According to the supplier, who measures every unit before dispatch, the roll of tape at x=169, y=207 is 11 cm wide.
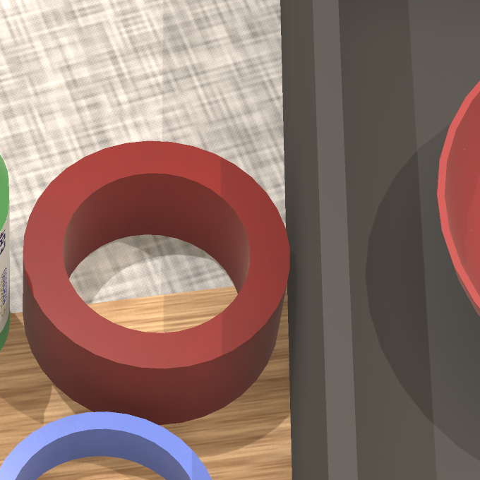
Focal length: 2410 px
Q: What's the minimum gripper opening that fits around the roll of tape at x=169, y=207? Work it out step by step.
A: Real size ≈ 11.0 cm, as given
No estimate is needed, so the answer is 11.0 cm.
